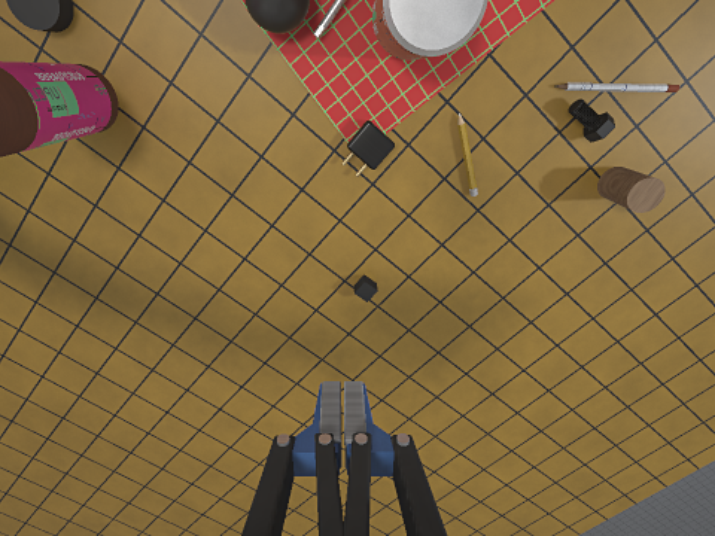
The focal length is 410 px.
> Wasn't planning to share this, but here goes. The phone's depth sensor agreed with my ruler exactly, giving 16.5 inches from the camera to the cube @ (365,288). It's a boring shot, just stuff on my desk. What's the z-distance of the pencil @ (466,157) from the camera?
approx. 14.8 inches
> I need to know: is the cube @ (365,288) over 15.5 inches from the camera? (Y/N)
Y
